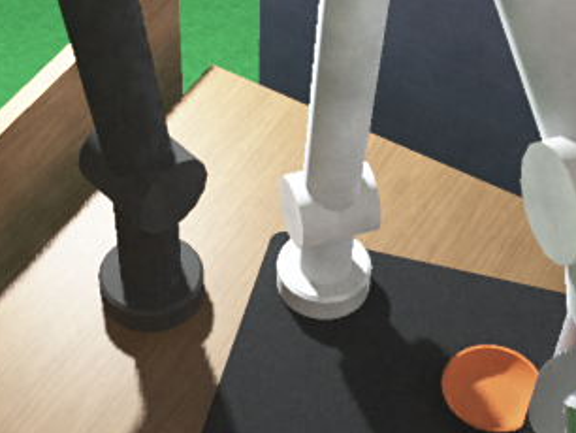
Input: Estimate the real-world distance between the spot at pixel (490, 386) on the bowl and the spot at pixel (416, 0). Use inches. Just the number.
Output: 18.5
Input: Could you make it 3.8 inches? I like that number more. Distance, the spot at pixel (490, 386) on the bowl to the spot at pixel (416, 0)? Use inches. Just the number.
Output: 18.5
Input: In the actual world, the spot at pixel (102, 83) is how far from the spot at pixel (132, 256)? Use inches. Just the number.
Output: 9.5
